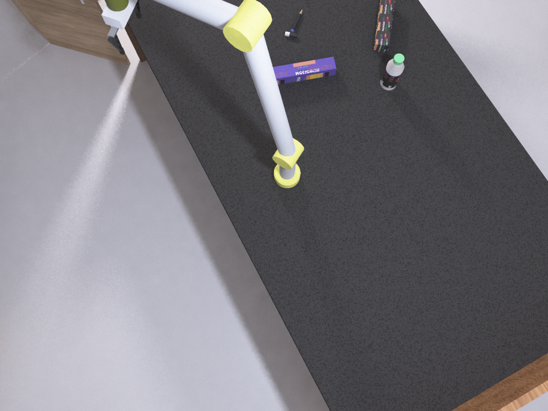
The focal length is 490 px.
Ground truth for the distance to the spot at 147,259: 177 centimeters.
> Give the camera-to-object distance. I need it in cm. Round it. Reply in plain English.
The depth of the spot at 147,259 is 177 centimeters.
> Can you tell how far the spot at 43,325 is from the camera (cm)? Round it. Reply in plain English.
The spot at 43,325 sits 171 centimeters from the camera.
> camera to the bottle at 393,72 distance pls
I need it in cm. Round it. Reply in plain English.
The camera is separated from the bottle at 393,72 by 121 centimeters.
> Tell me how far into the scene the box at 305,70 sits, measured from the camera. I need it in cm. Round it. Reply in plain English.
The z-distance from the camera to the box at 305,70 is 127 centimeters.
